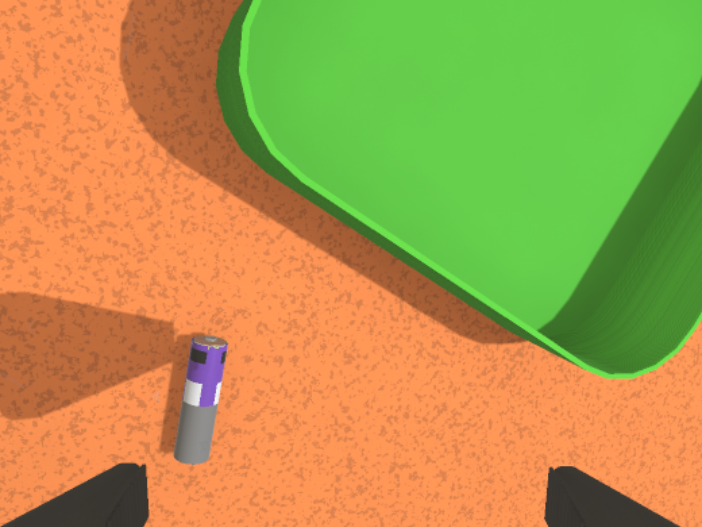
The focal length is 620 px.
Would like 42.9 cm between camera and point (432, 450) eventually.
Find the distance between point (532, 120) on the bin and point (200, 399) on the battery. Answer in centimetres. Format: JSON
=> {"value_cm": 19}
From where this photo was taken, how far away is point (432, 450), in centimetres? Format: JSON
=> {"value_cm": 30.4}
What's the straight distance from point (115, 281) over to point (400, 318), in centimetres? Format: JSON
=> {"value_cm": 12.2}
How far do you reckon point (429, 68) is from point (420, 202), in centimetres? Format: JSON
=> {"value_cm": 5.7}
